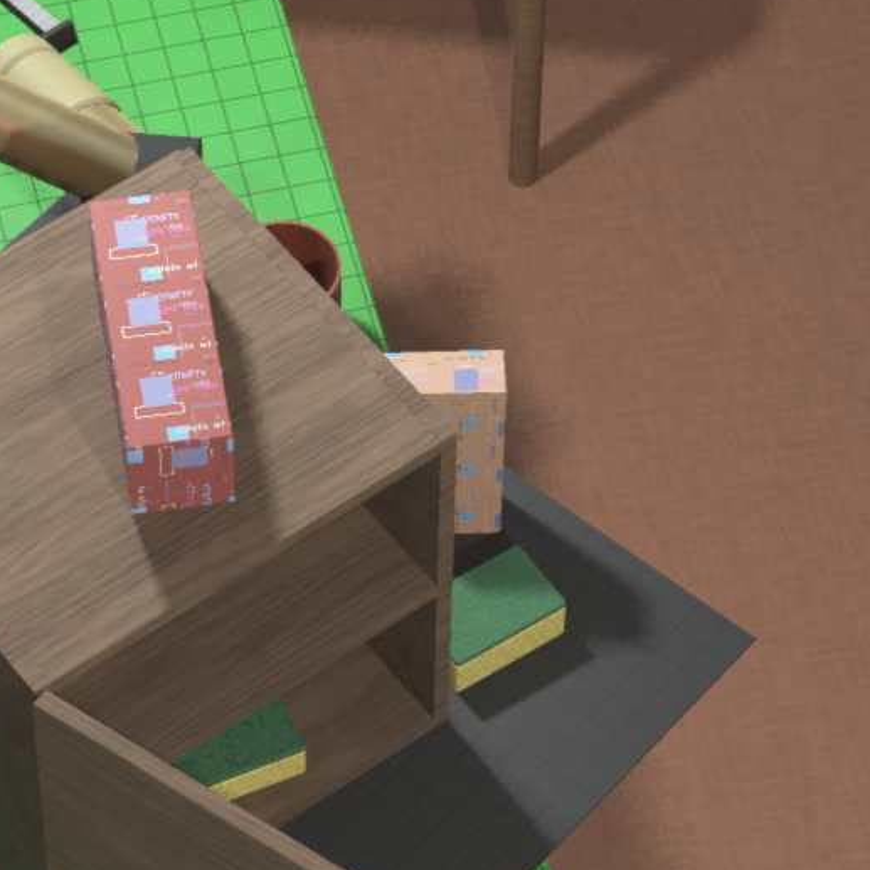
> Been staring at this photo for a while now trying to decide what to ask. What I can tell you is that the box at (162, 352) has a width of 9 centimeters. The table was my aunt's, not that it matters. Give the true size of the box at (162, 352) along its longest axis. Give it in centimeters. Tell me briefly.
27 centimeters end to end.
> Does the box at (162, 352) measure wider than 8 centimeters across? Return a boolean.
true
